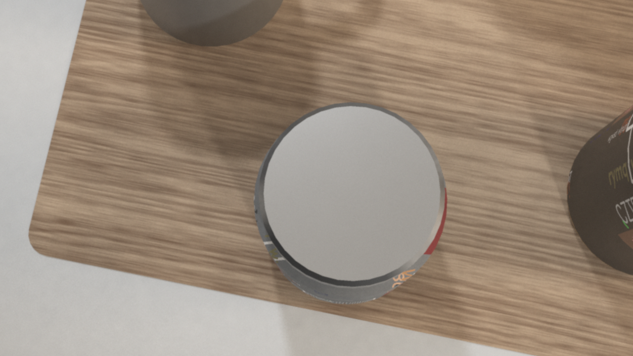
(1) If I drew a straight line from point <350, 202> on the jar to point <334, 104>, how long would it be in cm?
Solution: 4cm
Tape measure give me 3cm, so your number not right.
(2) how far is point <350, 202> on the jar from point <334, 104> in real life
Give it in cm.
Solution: 3cm
